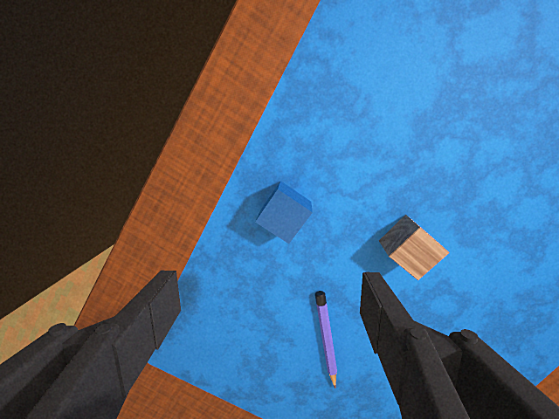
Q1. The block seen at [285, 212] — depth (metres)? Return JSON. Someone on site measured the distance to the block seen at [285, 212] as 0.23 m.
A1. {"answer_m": 0.23}

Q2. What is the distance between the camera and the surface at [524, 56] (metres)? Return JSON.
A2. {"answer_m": 0.216}

